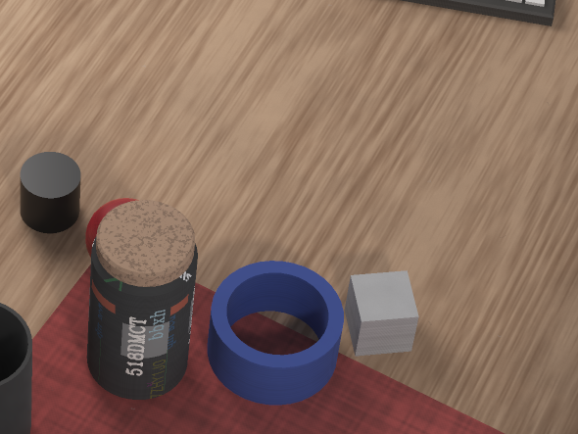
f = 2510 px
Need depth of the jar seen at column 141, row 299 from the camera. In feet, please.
5.8 ft
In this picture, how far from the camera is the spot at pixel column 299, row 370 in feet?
6 ft
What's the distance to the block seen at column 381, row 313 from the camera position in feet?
6.2 ft
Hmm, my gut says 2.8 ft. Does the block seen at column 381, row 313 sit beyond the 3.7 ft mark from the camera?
yes
